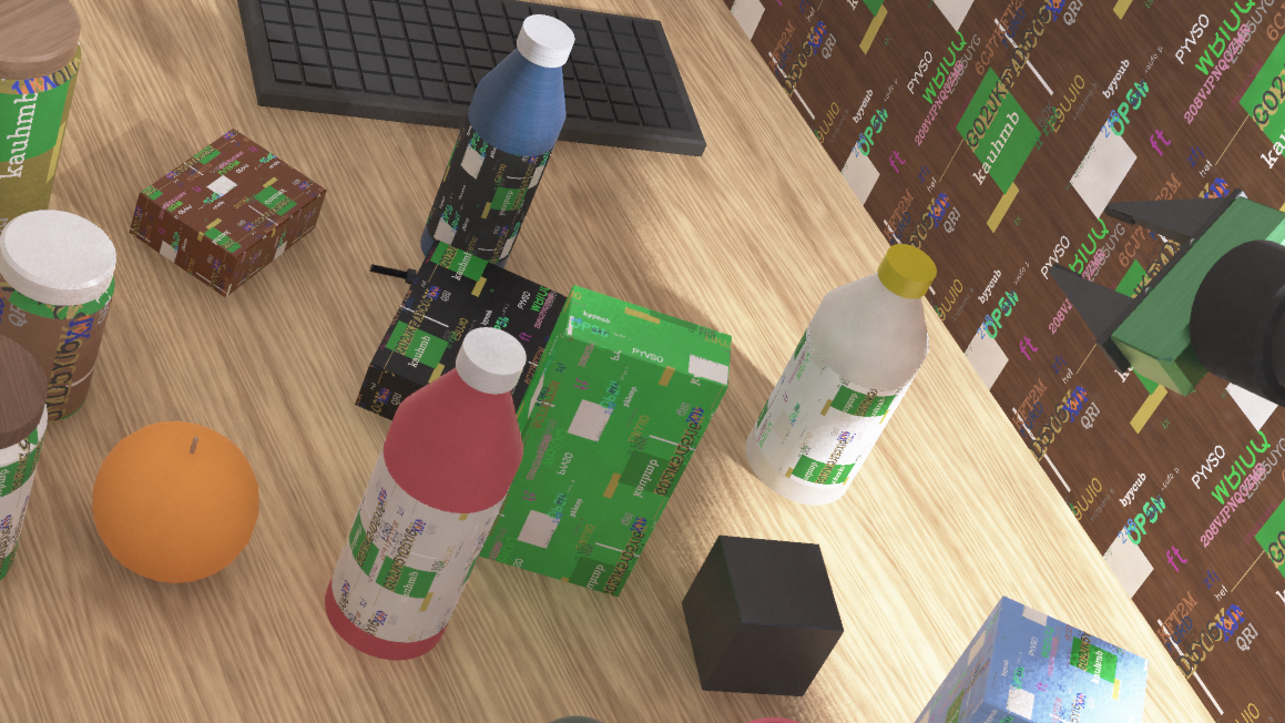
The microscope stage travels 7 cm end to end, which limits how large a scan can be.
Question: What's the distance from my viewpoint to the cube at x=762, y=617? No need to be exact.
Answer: It's about 120 cm away.

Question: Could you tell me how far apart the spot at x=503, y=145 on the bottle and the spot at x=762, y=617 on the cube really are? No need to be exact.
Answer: It comes to 32 cm.

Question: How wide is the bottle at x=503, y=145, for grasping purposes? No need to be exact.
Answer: Looks like 5 cm.

